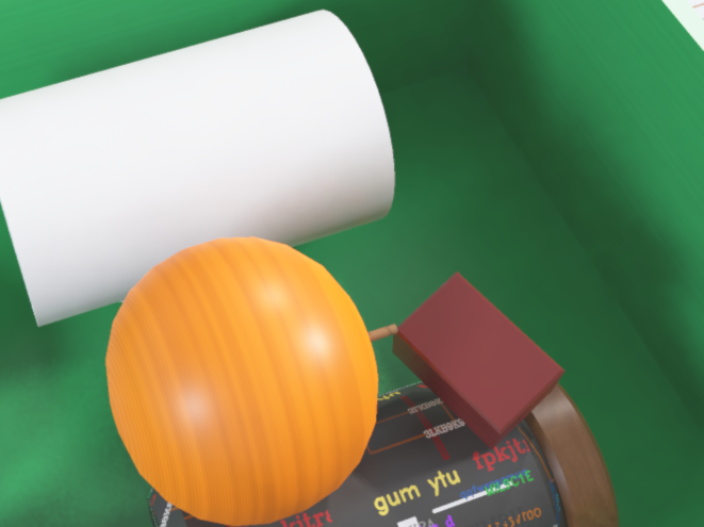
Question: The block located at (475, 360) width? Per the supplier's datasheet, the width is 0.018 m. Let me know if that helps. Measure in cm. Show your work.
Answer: True size ≈ 1.8 cm (given)
So the width is 1.8 cm.
